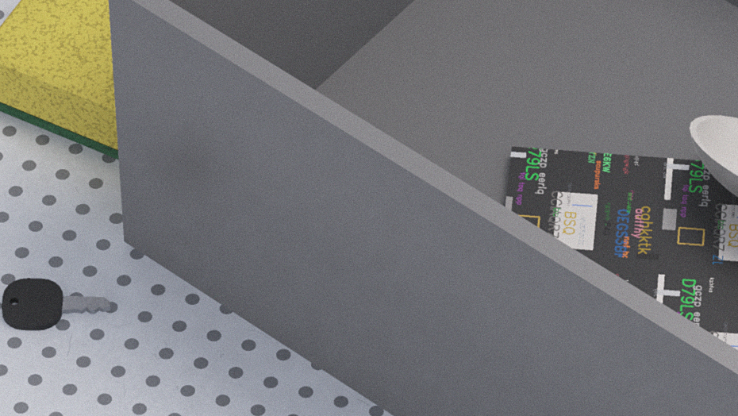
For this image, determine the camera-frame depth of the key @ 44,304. It's 204 centimeters away.
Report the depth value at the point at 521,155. Estimated at 209 centimeters.
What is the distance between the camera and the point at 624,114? Depth: 211 centimeters.
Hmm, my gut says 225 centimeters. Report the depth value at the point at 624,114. Roughly 211 centimeters.
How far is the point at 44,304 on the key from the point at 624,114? About 29 centimeters apart.
